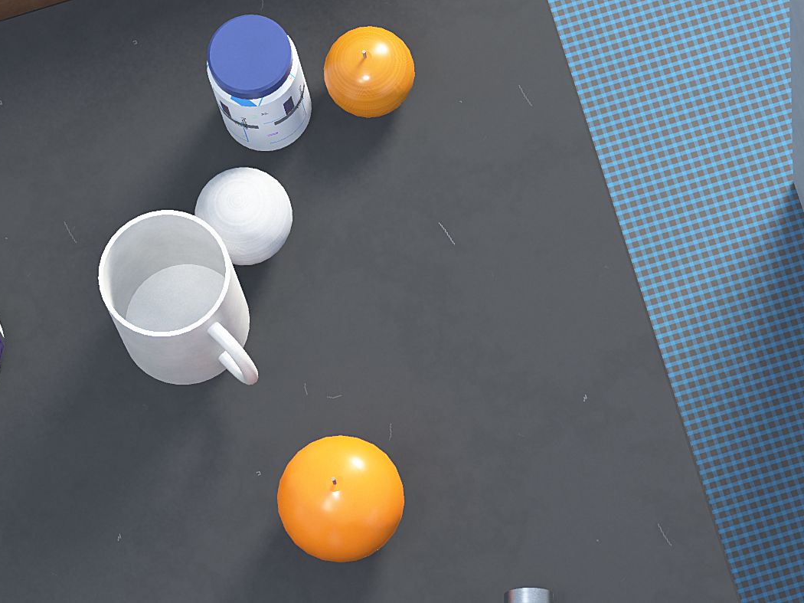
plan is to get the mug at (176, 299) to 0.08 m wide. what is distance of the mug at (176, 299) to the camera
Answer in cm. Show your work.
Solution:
Real span ~ 8.6 cm
Edges: (118, 329), (239, 283)
Span in the image = sqrt((239 - 118)**2 + (329 - 283)**2) = 129 px
Focal length ~ 4620 px
Depth = focal length * real span / span in the image = 4620 * 8.6 / 129 = 308.0 cm
